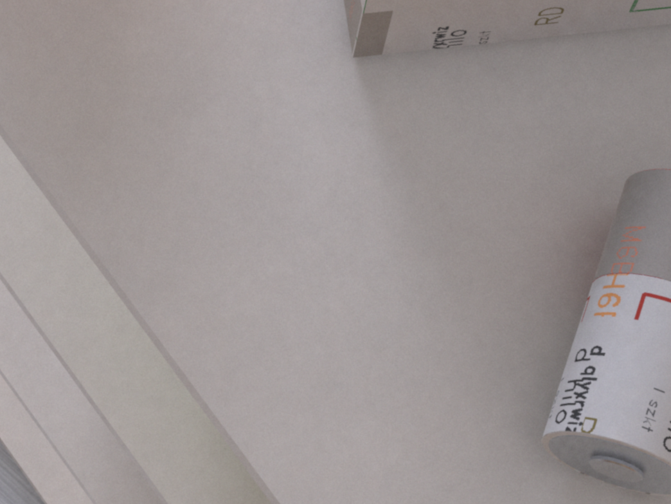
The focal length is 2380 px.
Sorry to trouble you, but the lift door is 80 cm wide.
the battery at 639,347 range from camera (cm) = 48.3
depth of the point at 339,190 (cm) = 52.3
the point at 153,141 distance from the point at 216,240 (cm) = 2.7
